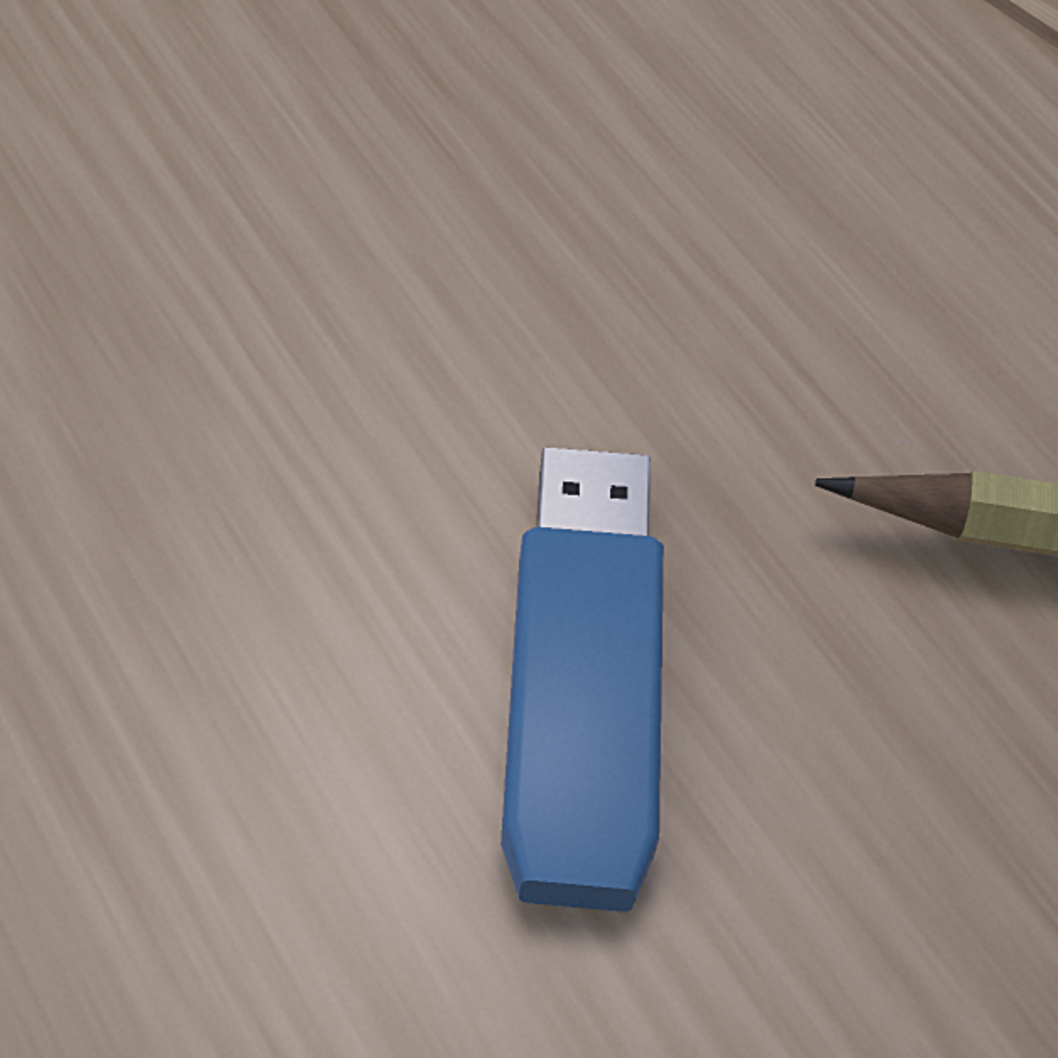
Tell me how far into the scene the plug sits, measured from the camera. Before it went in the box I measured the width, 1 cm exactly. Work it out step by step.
Physical size = 1.0 cm (from the question)
Edge pixels: (513, 674), (661, 684)
Size in the image = √((661 − 513)² + (684 − 674)²) = 148 px
Focal length ≈ 1960 px
Depth = focal length × physical size ÷ size in the image = 1960 × 1.0 ÷ 148 = 13.2 cm
